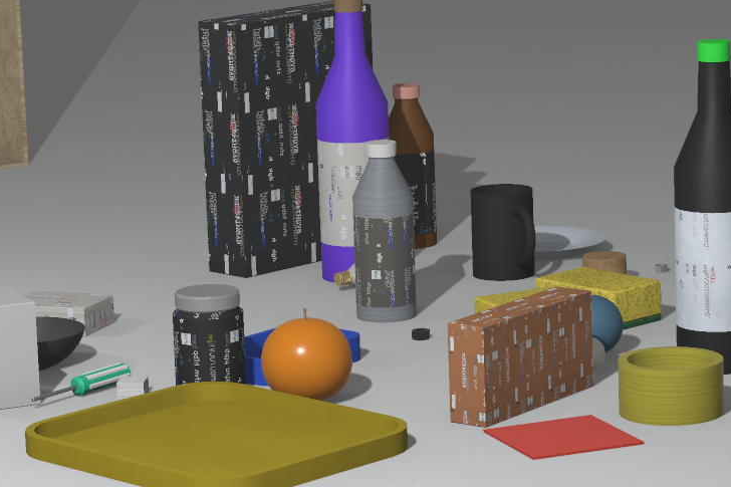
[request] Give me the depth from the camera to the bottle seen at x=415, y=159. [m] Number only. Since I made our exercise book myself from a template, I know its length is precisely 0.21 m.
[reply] 3.46
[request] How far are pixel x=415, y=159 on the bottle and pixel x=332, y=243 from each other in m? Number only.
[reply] 0.2
